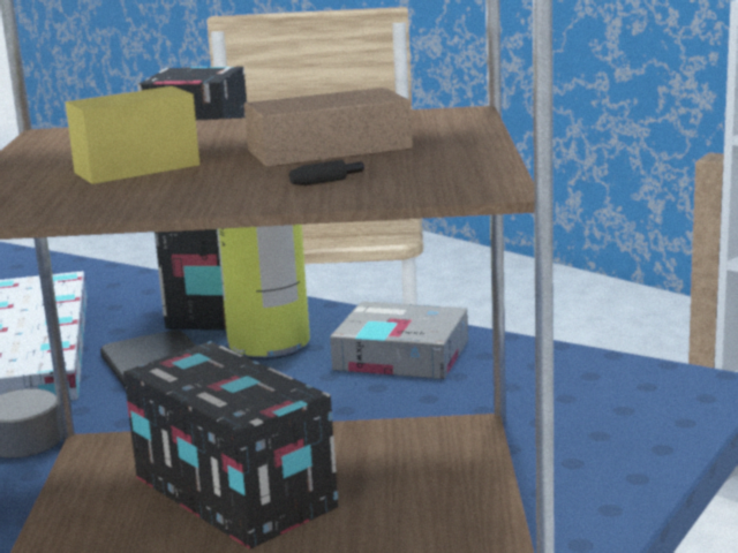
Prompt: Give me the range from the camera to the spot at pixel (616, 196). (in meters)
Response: 3.392 metres

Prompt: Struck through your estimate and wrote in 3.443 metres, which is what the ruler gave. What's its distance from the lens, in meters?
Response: 3.443 metres

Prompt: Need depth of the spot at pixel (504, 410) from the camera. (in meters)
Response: 0.867 metres

